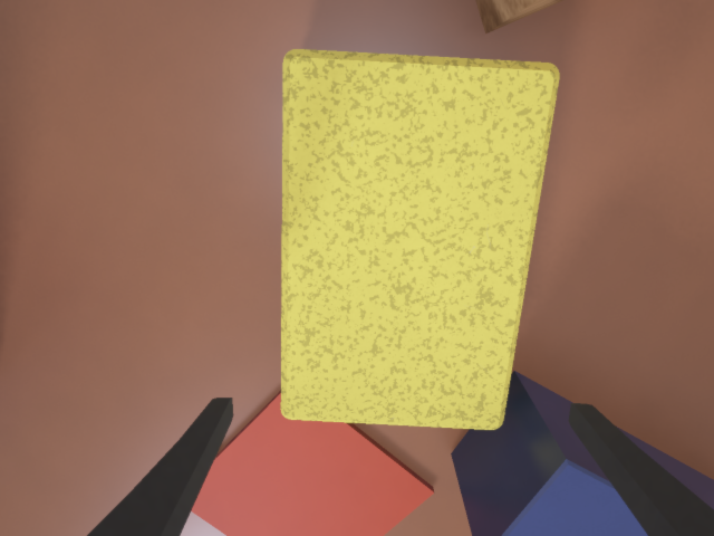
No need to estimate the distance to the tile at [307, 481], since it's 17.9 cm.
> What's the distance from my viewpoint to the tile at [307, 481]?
17.9 cm
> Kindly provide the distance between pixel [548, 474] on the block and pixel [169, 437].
about 12.8 cm
